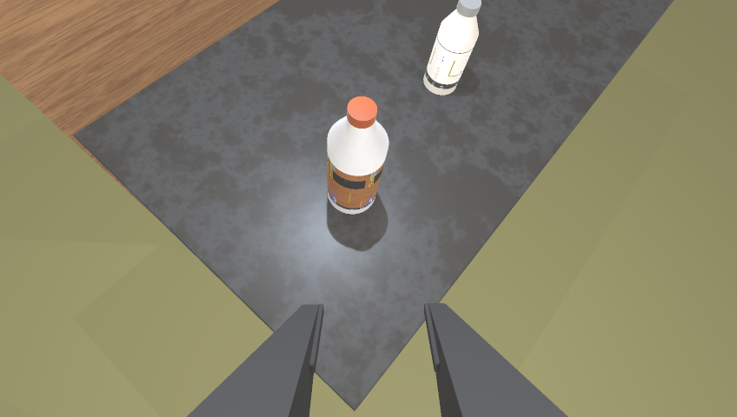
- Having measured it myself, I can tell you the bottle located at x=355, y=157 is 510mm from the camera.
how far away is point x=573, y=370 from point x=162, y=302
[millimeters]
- 1762mm
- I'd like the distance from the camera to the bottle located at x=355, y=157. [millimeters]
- 510mm
